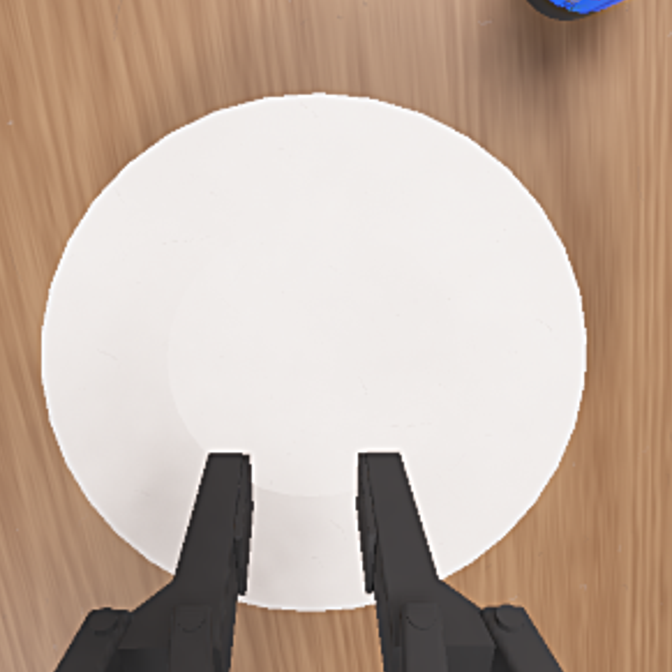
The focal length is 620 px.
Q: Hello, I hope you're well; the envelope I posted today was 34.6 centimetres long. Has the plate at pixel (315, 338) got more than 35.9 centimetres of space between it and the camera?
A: No.
